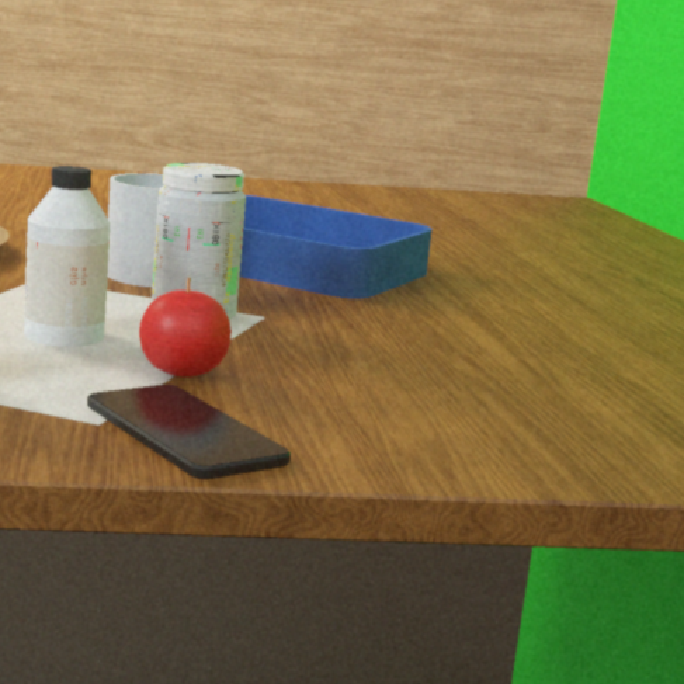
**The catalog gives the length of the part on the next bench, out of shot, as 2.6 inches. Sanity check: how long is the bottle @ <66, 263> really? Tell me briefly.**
I make the bottle @ <66, 263> about 5.3 inches.

